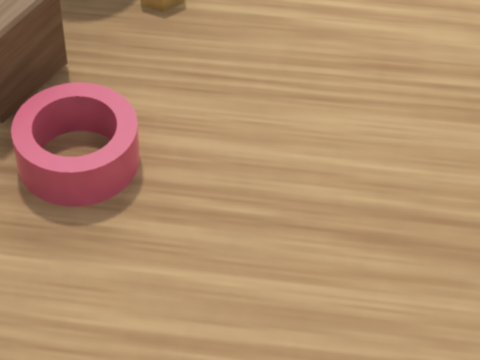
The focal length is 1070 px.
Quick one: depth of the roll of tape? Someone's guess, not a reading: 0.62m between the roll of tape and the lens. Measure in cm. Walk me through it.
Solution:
Actual span ≈ 4.6 cm
Edge pixels: (14, 150), (138, 138)
Span in the image = √((138 - 14)² + (150 - 138)²) = 125 px
Depth = focal length × actual span / span in the image = 1070 × 4.6 / 125 = 39.4 cm
